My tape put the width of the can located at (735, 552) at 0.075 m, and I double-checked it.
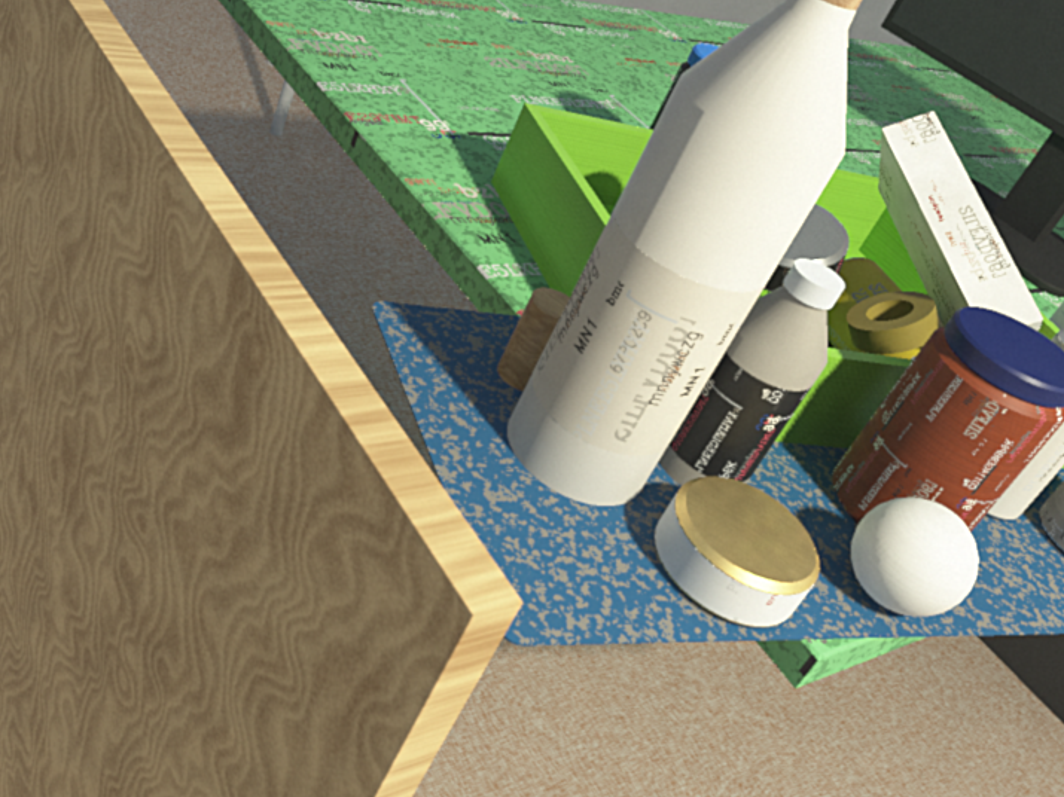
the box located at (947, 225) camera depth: 0.741 m.
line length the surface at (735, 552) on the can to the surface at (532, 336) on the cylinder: 0.164 m.
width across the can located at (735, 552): 0.075 m.
